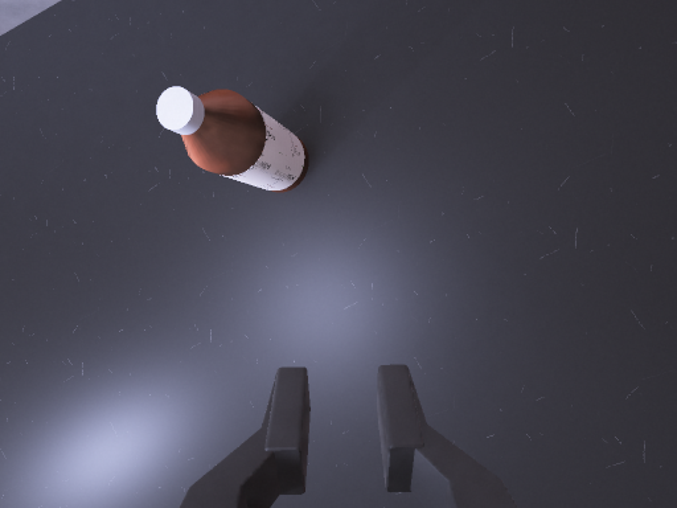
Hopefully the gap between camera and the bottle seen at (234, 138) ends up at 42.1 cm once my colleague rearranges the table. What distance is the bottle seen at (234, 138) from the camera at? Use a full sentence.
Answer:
Seen from the camera, the bottle seen at (234, 138) lies at a depth of 31.2 cm.
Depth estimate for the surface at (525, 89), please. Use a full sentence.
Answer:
The camera sees the surface at (525, 89) at a depth of 38.8 cm.
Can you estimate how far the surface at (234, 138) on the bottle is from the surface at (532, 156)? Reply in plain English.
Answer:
Straight-line distance, the surface at (234, 138) on the bottle to the surface at (532, 156): 27.9 cm.
